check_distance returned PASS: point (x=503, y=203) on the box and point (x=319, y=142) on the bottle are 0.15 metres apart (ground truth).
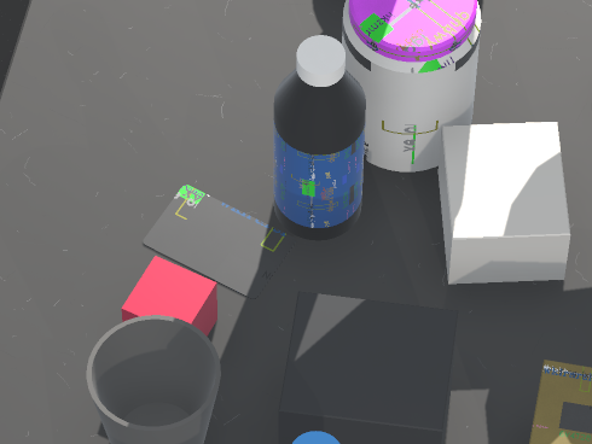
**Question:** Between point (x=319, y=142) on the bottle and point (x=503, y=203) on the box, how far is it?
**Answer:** 0.15 metres

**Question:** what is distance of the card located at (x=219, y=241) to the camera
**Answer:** 2.35 metres

